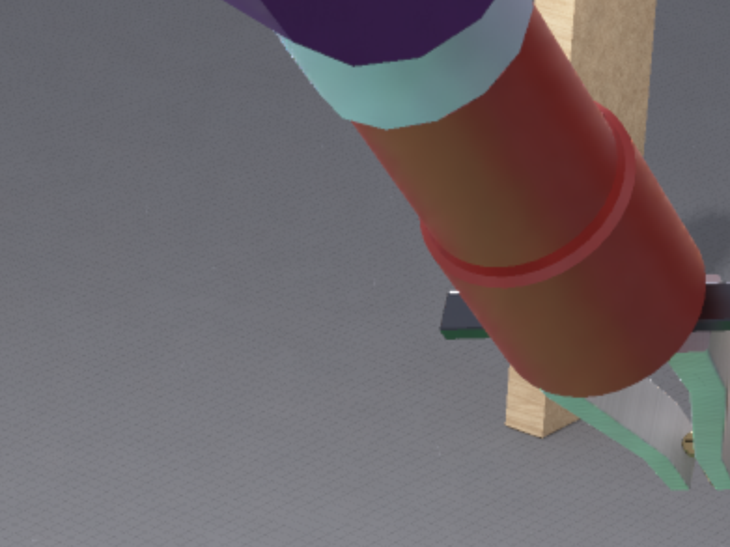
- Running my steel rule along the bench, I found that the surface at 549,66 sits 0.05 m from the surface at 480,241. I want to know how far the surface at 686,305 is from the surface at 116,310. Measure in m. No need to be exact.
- approx. 3.16 m
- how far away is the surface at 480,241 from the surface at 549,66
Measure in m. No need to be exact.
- 0.05 m
